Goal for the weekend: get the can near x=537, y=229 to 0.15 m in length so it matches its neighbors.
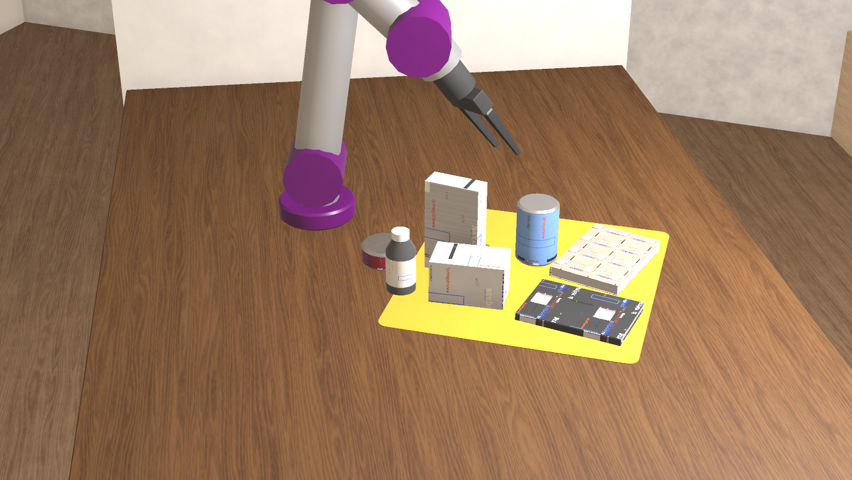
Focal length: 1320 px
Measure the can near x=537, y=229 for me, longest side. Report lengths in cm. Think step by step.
Depth ≈ 230.2 cm
Opposite edges: (536, 265), (538, 194)
Span in the image = √((538 − 536)² + (265 − 194)²) = 71 px
Physical span = depth × span in the image / focal length = 230.2 × 71 / 1320 = 12.4 cm
